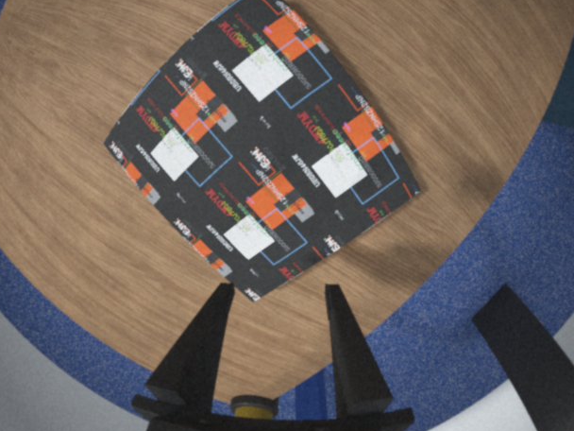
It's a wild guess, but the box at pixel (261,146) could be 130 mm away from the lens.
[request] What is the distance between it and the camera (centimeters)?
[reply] 15.9
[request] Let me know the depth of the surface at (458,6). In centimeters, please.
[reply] 12.6
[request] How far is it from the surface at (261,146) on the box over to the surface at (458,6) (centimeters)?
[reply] 22.6
